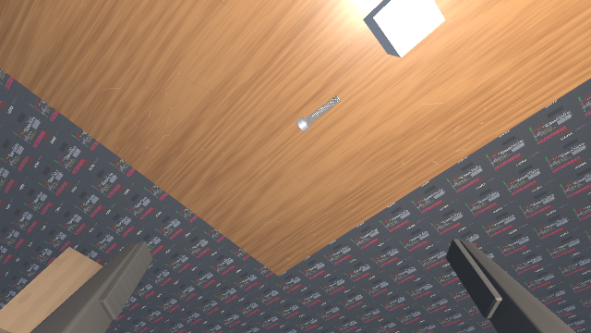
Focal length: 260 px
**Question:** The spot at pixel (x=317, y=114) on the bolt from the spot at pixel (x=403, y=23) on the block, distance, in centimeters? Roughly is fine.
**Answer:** 15 centimetres

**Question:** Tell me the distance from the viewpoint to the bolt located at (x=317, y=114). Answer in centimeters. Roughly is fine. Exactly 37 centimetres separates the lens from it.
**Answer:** 37 centimetres

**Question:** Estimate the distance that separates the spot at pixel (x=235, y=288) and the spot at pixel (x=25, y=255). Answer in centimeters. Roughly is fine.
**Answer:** 114 centimetres

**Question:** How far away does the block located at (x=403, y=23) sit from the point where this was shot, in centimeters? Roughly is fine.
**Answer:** 28 centimetres

